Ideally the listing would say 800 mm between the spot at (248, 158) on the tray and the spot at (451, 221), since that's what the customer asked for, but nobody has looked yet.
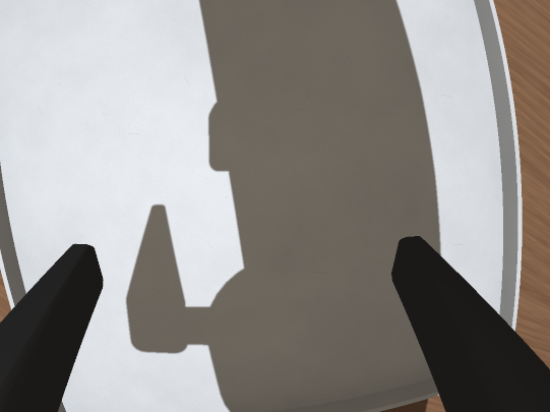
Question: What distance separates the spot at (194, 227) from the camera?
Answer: 184 mm

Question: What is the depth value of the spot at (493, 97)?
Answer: 187 mm

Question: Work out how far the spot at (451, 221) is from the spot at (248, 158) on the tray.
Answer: 115 mm

